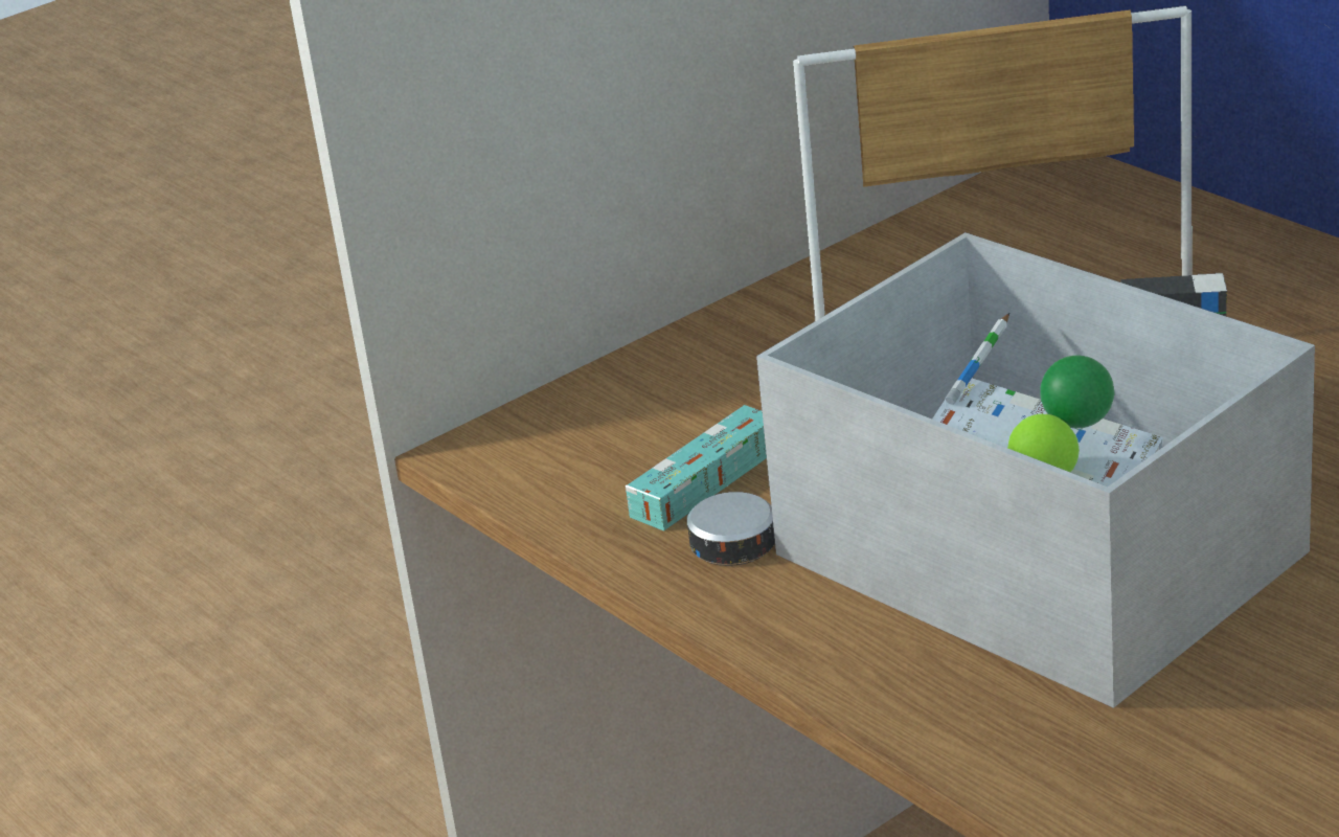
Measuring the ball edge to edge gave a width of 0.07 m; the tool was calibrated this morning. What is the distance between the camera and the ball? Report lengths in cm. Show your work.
Actual span ≈ 7.0 cm (from the question)
Edge pixels: (1046, 371), (1109, 409)
Span in the image = √((1109 - 1046)² + (409 - 371)²) = 74 px
Focal length ≈ 2570 px
Depth = focal length × actual span / span in the image = 2570 × 7.0 / 74 = 243.1 cm
